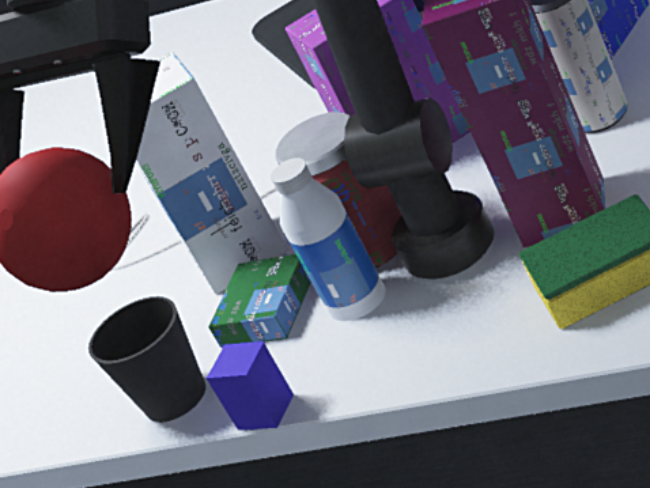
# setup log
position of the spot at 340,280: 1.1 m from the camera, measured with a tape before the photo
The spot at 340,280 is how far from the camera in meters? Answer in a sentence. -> I'll go with the given 1.1 m.
